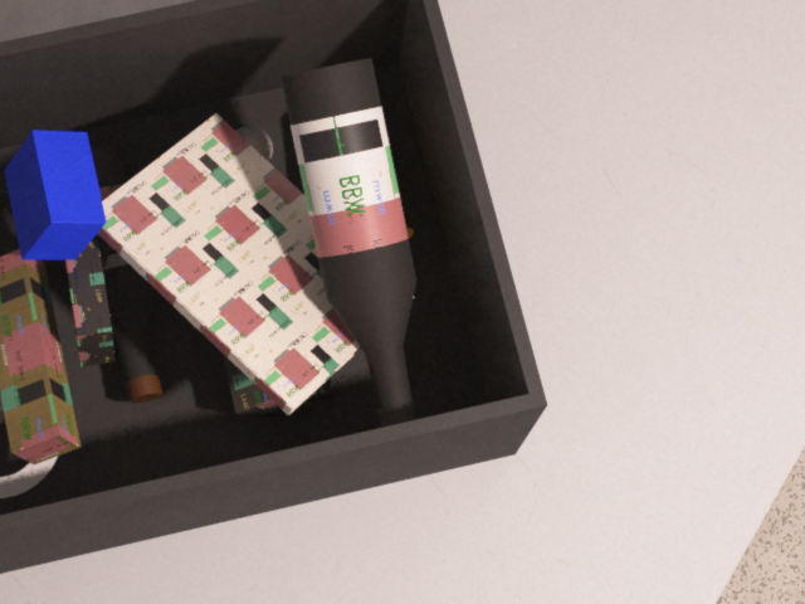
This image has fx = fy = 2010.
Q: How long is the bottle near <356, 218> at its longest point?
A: It's 0.3 metres long.
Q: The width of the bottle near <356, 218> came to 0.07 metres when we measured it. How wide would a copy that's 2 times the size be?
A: That comes to 0.14 metres.
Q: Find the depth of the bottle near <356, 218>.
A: That's 1.52 metres.
